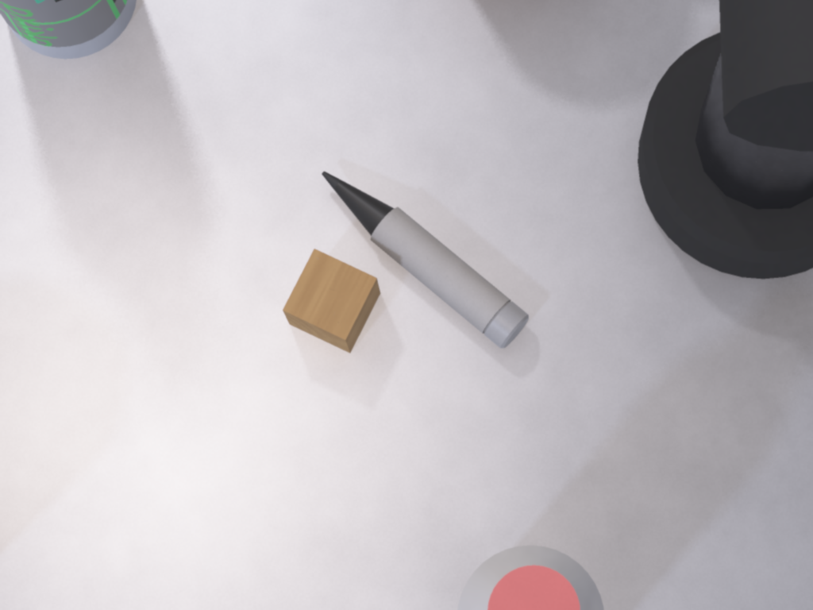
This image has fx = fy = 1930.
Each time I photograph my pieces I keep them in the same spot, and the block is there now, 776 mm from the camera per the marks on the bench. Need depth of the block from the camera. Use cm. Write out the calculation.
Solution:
Depth ≈ 77.6 cm, as given
There's nothing to calculate: the depth is 77.6 cm.
